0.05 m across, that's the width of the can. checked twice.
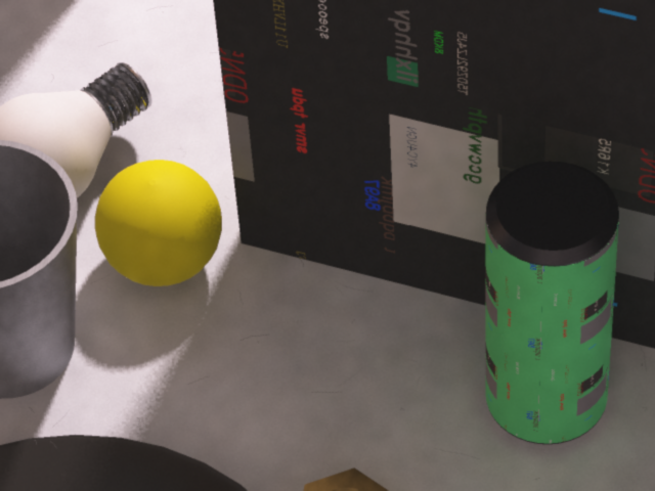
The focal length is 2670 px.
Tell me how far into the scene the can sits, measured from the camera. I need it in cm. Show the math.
True size ≈ 5.0 cm, as given
Edges: (485, 303), (613, 303)
Size in the image = 613 - 485 = 128 px
Distance from the camera = focal length · true size / size in the image = 2670 · 5.0 / 128 = 104.3 cm
